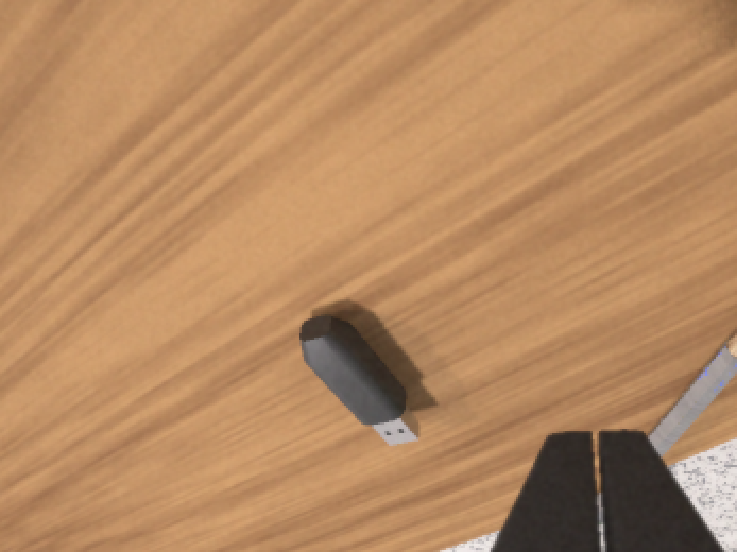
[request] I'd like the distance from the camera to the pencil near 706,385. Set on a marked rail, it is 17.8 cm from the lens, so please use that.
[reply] 17.8 cm.
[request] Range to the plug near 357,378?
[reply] It's 17.8 cm away.
